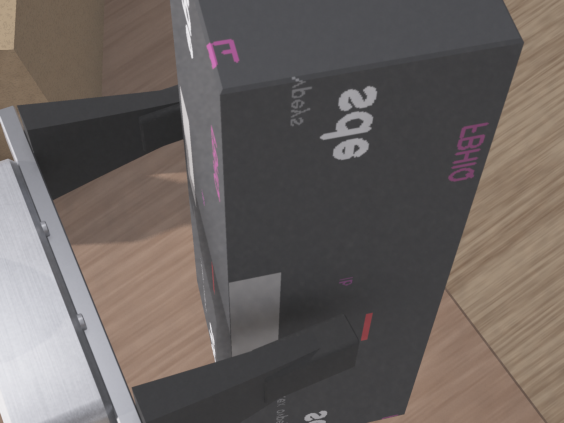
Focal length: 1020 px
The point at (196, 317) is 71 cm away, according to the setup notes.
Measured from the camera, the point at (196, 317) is 71 cm away.
